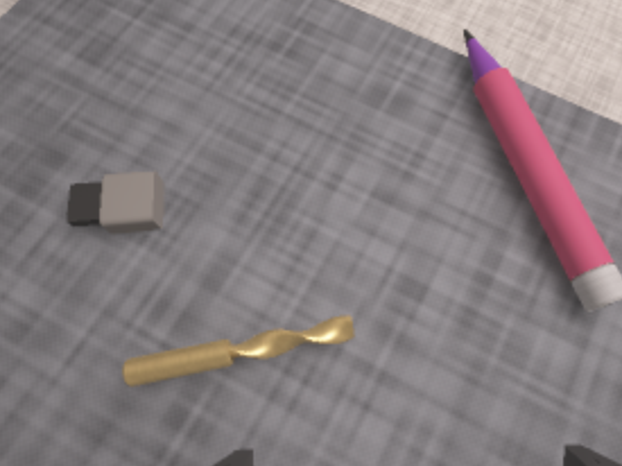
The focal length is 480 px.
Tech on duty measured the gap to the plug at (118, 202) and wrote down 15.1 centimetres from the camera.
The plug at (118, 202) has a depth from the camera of 15.1 centimetres.
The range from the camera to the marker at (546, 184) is 14 centimetres.
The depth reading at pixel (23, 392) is 14.1 centimetres.
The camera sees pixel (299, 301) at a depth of 14.5 centimetres.
